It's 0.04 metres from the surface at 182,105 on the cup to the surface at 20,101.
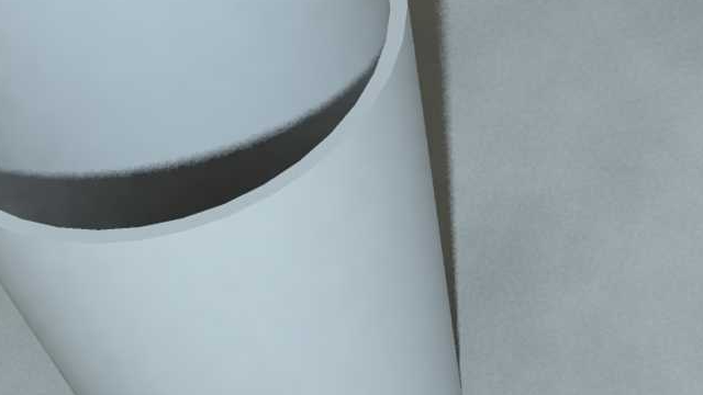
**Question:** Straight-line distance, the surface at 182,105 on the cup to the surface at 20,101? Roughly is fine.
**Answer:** 0.04 metres.

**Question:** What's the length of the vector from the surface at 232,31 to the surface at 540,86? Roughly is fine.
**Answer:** 0.1 metres.

